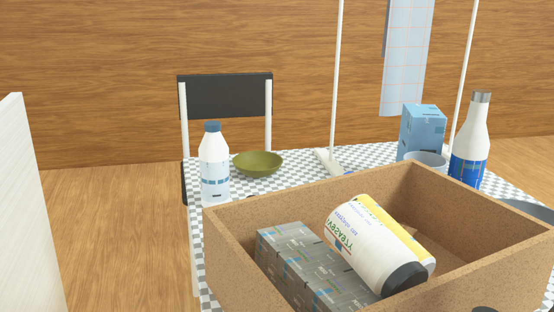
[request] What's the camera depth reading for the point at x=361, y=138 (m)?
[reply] Around 3.415 metres
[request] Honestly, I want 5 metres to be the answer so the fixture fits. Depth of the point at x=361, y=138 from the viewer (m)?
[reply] Around 3.415 metres
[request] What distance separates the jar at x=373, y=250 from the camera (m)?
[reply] Around 0.478 metres
